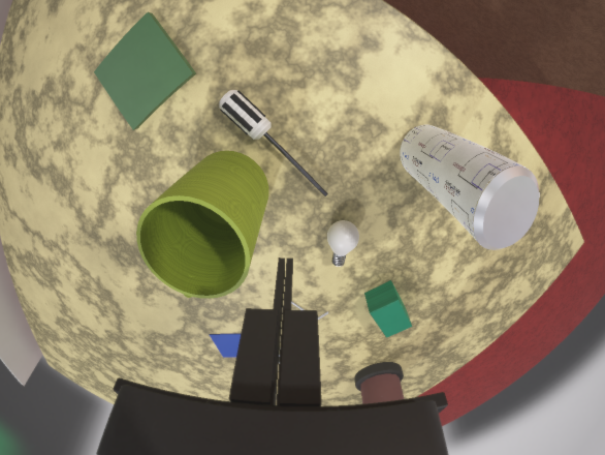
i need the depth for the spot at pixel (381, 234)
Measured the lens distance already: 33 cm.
33 cm.
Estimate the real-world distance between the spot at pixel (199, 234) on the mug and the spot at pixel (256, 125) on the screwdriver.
13.2 cm.
